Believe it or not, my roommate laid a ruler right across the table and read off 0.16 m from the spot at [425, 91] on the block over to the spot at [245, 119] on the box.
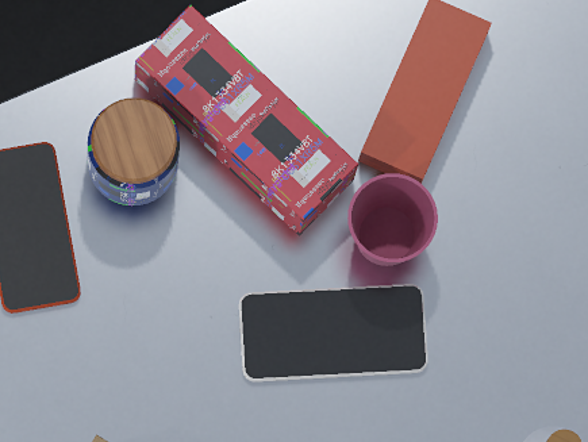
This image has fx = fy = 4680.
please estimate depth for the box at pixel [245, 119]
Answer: 3.88 m from the camera.
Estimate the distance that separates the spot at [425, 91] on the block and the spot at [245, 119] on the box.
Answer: Using the given value, 0.16 m.
